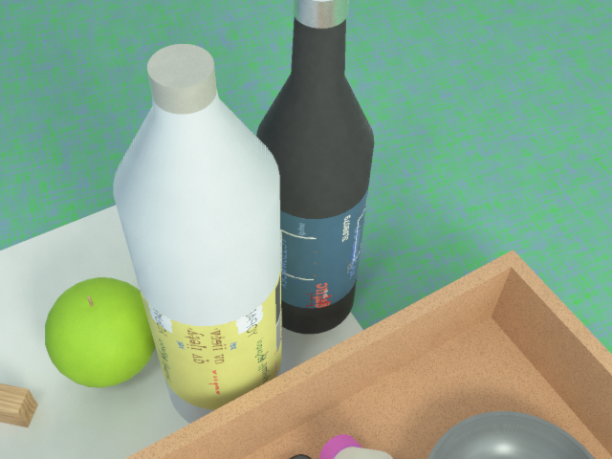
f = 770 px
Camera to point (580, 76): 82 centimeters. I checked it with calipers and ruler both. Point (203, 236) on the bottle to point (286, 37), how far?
51.7 centimeters

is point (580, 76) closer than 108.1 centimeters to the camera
yes

